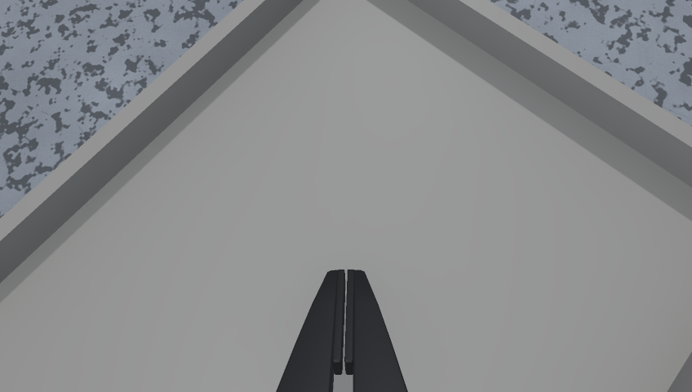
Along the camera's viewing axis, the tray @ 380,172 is 14 centimetres out.
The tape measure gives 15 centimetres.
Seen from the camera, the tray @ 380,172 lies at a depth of 15 centimetres.
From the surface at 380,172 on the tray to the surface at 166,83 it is 10 centimetres.
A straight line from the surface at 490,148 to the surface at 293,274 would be 10 centimetres long.
